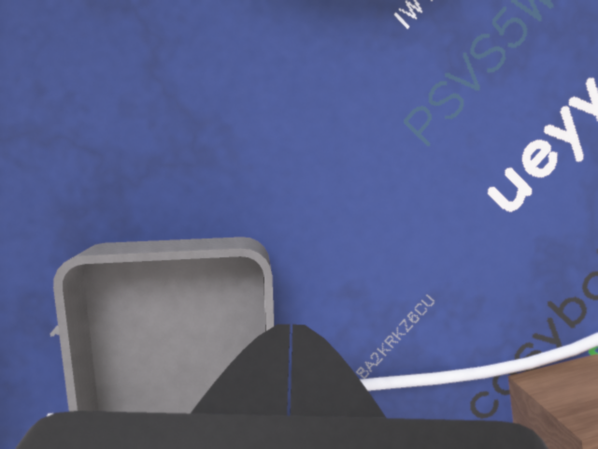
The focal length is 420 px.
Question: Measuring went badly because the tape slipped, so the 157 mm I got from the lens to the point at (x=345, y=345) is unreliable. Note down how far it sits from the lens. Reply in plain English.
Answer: Somewhere near 200 mm.

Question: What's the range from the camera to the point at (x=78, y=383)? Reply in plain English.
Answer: 170 mm from the camera.

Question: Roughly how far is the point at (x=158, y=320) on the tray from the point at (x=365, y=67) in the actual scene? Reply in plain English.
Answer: Somewhere around 142 mm.

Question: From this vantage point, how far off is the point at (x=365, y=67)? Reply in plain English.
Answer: That's 180 mm.

